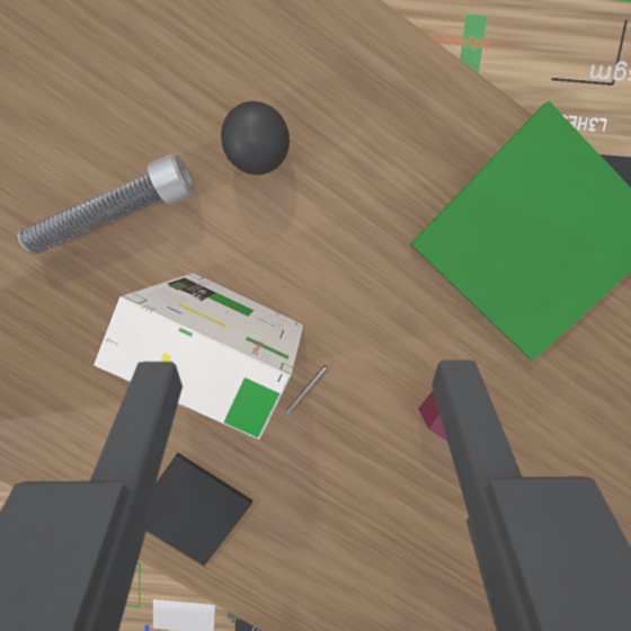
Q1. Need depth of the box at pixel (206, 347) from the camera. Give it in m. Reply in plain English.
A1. 0.17 m from the camera.

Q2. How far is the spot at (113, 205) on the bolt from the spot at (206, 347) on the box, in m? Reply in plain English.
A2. Close to 0.12 m.

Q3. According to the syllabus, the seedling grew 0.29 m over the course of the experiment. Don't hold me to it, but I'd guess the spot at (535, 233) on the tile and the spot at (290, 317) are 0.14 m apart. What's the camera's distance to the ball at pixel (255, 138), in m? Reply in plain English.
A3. 0.21 m from the camera.

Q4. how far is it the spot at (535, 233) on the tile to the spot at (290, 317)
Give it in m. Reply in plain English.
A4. Approximately 0.15 m.

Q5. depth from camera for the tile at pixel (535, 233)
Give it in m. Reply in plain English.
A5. Roughly 0.24 m from the viewpoint.

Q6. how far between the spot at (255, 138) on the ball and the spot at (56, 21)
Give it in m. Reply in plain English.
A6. Just about 0.14 m.

